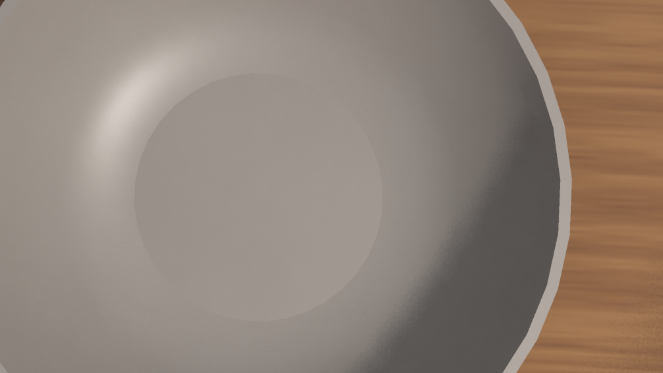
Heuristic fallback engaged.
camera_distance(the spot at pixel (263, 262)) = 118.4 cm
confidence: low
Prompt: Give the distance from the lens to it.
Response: That's 94.7 cm.

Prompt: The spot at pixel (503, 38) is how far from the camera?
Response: Around 90.8 cm.

